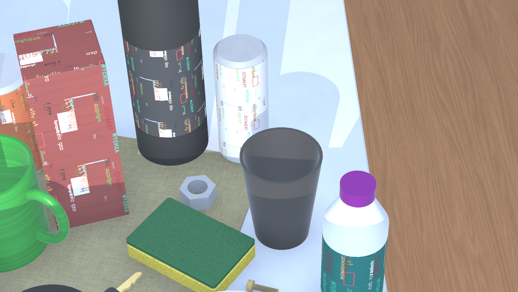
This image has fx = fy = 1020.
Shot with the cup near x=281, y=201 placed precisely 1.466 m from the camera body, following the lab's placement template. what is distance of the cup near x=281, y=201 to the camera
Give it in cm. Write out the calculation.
Distance = 146.6 cm (given)
Answer: 146.6 cm
